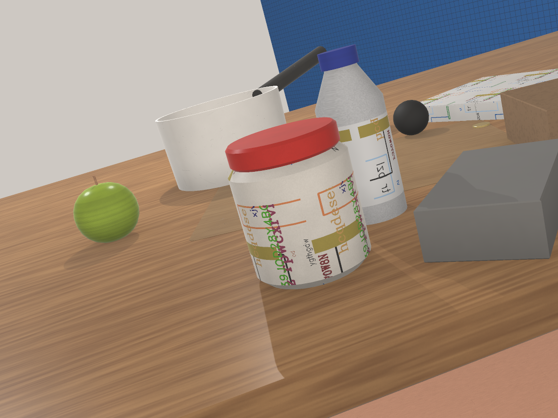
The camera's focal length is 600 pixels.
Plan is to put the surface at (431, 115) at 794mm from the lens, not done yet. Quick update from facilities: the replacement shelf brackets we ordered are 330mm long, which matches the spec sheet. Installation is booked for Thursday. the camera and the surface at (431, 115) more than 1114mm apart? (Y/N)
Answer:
N
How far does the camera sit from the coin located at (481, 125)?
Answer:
The camera is 685mm from the coin located at (481, 125).
